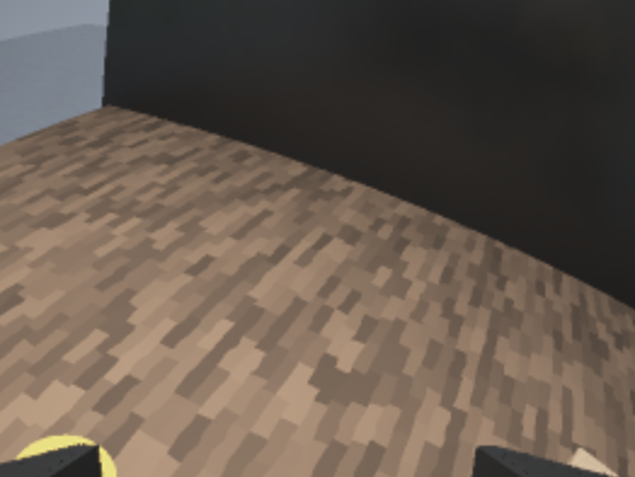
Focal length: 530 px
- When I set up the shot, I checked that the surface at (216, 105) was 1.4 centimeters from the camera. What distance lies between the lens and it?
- That 1.4 centimeters doesn't fit this picture. I'd estimate 62.7 centimeters.
